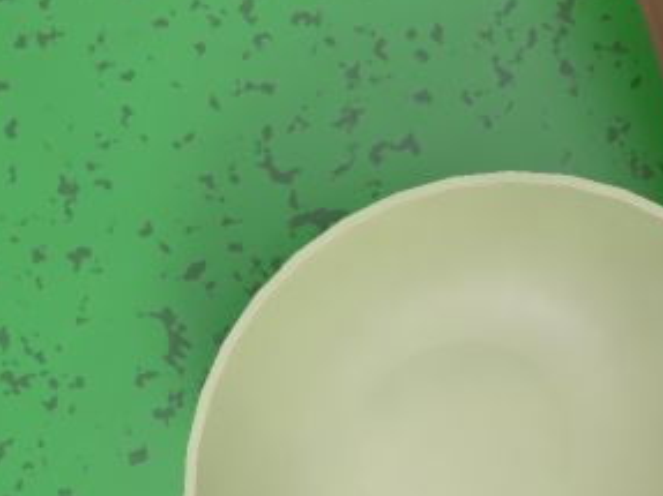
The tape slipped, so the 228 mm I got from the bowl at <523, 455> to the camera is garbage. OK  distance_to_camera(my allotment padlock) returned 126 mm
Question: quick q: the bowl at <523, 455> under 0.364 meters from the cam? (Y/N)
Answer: Y

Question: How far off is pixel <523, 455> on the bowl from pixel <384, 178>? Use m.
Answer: 0.109

